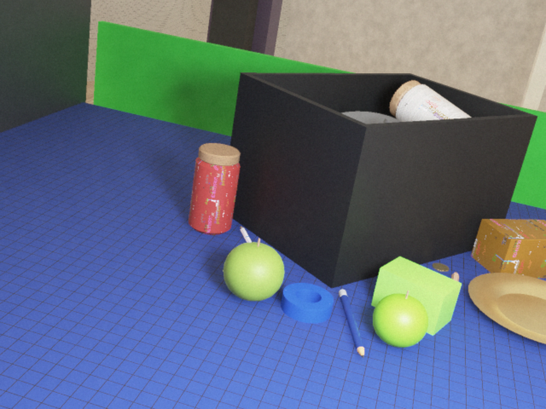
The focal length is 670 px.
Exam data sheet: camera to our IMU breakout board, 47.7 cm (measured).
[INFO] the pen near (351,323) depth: 78.3 cm
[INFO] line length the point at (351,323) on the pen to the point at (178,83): 89.3 cm
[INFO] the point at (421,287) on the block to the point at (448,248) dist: 23.5 cm
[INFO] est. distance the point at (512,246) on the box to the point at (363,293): 24.8 cm
